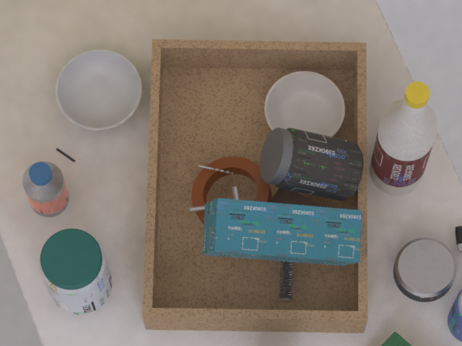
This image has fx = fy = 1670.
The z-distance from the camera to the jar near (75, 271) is 217 centimetres.
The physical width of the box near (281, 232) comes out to 7 centimetres.
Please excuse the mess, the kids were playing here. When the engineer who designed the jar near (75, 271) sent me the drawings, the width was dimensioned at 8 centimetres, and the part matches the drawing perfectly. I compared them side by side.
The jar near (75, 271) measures 8 centimetres across.
